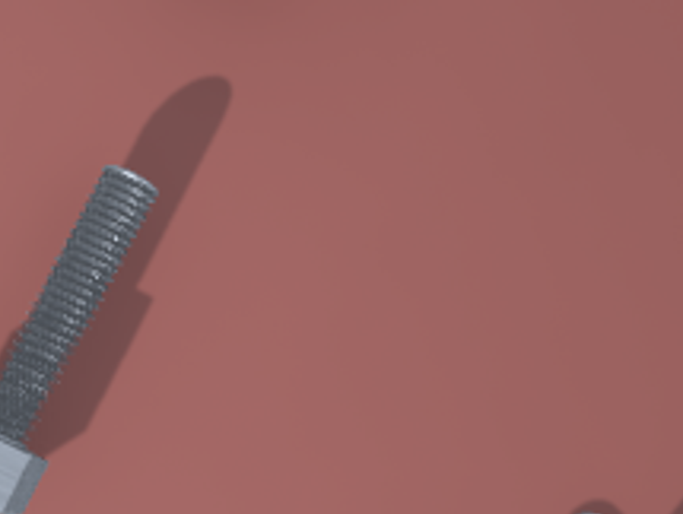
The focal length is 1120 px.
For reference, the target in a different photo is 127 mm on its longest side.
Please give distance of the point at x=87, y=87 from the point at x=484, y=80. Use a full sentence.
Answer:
From the point at x=87, y=87 to the point at x=484, y=80 it is 91 mm.
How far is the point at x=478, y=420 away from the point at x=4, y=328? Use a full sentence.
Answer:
The segment joining the point at x=478, y=420 and the point at x=4, y=328 has a length of 105 mm.
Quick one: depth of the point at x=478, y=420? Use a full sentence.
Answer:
Measured from the camera, the point at x=478, y=420 is 252 mm away.
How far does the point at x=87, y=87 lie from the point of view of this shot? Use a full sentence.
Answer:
The range from the camera to the point at x=87, y=87 is 219 mm.
